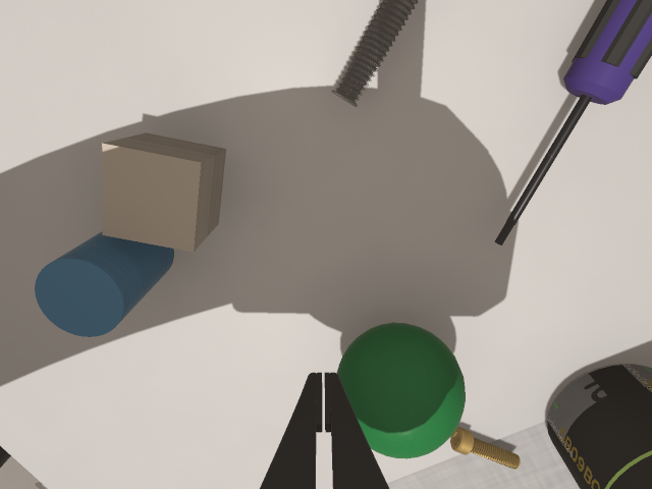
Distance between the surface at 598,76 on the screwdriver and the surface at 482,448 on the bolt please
185 mm.
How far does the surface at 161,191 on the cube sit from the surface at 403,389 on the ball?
117 mm.
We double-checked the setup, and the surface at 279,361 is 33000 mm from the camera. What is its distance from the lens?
33000 mm can't be right. It looks like about 217 mm.
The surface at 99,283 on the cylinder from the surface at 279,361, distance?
101 mm.
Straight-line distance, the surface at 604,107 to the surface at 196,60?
166 mm.
